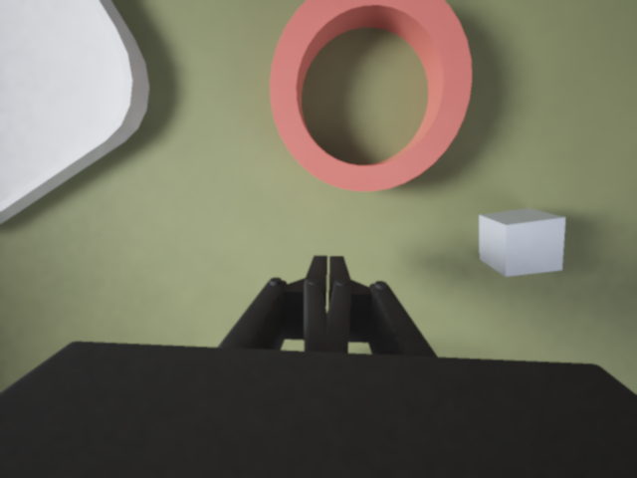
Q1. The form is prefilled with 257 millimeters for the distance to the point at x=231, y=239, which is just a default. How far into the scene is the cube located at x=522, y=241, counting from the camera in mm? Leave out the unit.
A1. 159

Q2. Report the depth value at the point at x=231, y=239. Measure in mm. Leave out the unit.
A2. 200

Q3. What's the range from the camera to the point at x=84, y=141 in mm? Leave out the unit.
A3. 185

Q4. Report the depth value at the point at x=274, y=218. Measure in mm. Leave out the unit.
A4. 195

